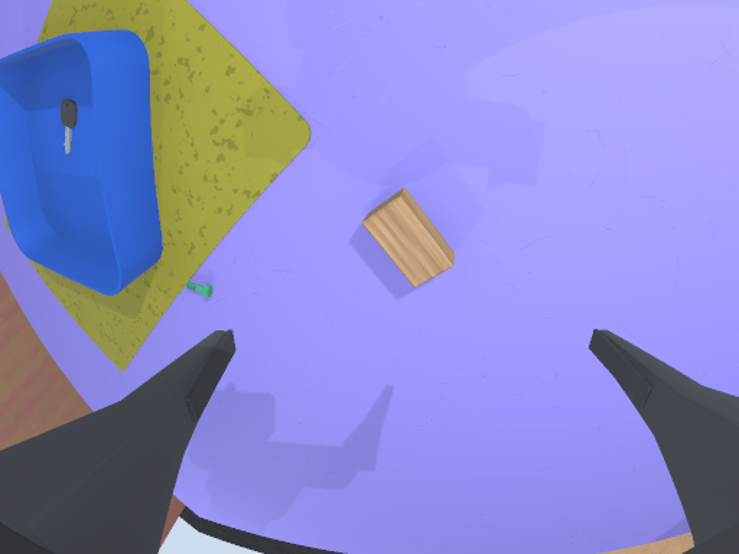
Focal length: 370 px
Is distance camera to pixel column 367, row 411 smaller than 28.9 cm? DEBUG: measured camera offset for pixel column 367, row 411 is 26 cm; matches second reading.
yes
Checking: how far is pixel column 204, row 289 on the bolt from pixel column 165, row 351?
11.3 cm
